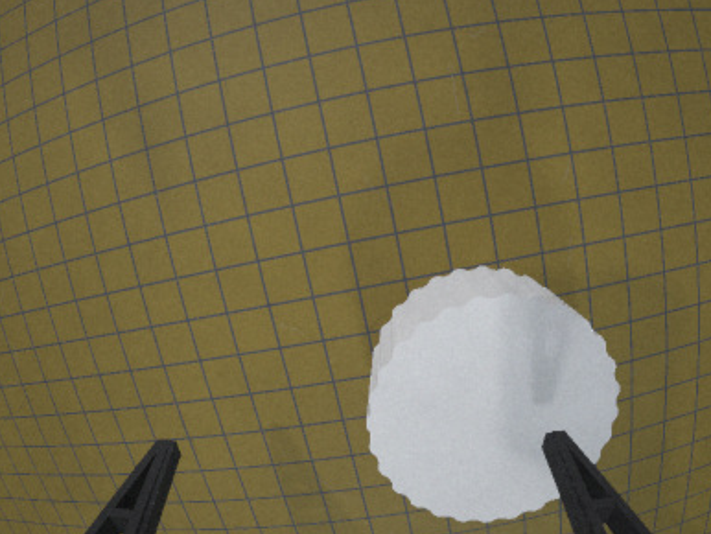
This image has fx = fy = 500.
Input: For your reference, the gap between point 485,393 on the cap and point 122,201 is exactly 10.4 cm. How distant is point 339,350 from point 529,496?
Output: 6.1 cm
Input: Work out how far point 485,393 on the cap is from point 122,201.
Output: 10.4 cm
